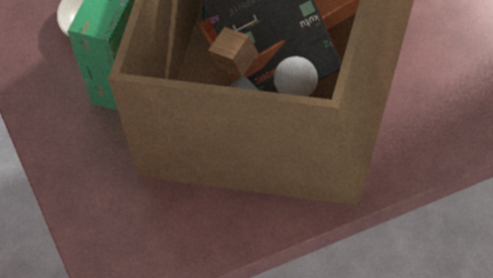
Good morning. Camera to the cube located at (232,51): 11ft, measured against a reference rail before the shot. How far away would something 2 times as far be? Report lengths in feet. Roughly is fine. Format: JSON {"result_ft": 22}
